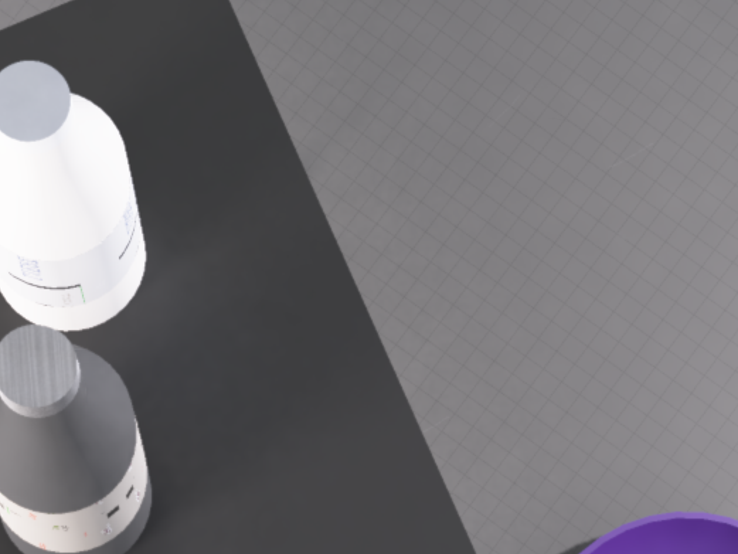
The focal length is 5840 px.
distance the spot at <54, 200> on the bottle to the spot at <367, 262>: 0.65 metres
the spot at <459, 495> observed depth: 2.75 metres
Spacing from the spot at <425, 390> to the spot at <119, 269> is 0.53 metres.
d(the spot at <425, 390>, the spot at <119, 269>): 0.53 metres
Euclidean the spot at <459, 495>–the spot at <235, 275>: 0.47 metres
